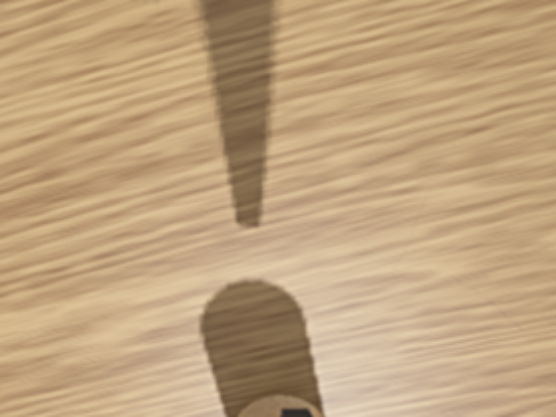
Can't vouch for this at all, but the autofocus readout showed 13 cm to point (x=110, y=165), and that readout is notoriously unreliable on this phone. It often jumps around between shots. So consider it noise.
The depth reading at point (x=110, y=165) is 16 cm.
